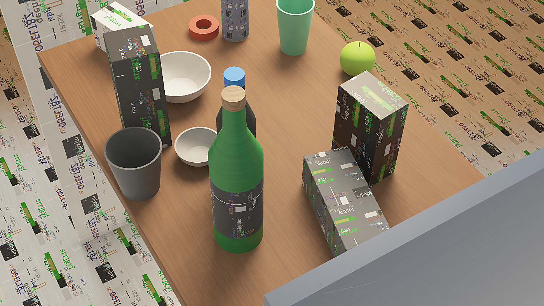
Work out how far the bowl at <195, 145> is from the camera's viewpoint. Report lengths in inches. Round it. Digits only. 48
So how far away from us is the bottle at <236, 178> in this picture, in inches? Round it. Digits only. 37
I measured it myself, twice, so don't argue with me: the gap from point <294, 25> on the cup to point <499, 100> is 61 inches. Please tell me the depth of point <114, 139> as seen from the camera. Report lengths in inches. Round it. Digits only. 44
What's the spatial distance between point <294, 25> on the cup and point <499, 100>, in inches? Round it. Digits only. 61
